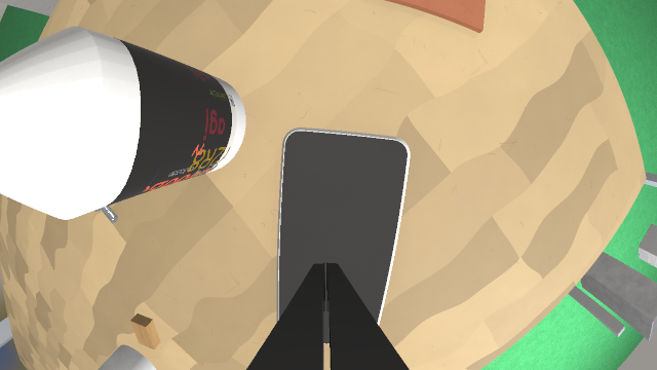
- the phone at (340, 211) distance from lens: 5.9 inches
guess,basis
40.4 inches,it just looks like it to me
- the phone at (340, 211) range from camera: 5.9 inches
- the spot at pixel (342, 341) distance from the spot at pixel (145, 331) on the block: 8.9 inches
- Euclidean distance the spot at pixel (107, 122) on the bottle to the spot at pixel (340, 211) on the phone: 4.8 inches
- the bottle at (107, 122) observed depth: 1.9 inches
